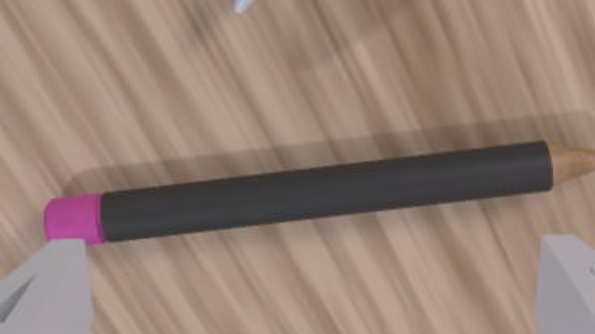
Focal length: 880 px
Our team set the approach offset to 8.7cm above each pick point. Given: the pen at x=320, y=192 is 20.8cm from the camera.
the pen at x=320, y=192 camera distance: 20.8cm.
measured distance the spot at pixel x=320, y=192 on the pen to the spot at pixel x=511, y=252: 5.8cm.
